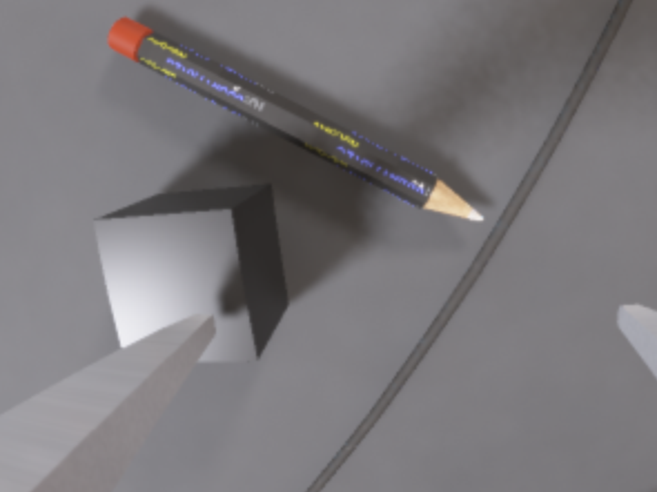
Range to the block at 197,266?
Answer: 127 mm
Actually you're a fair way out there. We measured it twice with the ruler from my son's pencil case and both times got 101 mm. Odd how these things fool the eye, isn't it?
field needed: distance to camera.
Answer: 101 mm
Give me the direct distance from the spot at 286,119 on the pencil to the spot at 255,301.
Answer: 39 mm
